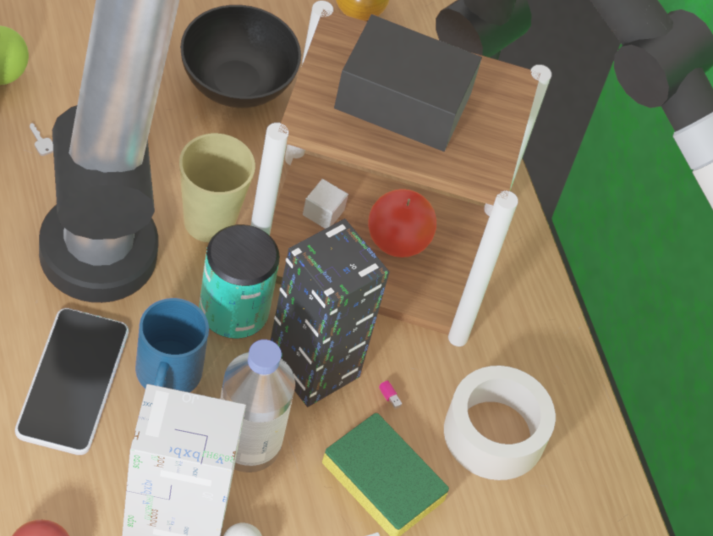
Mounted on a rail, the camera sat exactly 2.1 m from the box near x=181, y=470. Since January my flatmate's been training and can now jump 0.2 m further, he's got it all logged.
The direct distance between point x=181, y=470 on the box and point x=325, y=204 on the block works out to 0.53 m.
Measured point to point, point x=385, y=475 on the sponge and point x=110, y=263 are 0.44 m apart.
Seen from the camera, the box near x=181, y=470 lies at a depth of 2.1 m.
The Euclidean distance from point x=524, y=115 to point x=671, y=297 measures 0.96 m.
